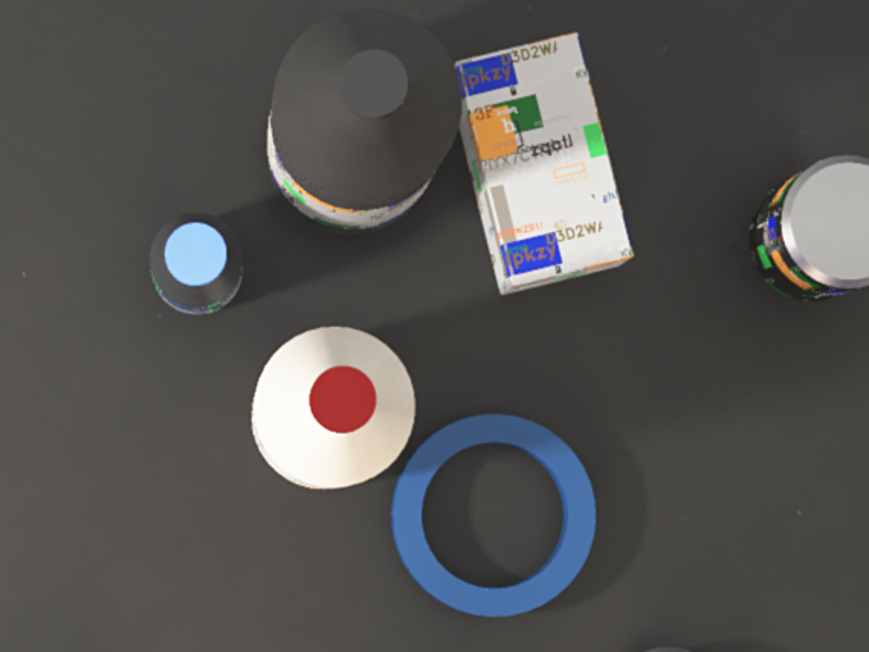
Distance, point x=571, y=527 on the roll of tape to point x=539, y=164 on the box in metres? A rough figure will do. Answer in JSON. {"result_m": 0.2}
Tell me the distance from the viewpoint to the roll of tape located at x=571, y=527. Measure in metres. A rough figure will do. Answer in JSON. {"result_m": 1.9}
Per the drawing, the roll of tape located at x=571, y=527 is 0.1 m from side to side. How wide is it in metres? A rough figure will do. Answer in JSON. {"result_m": 0.1}
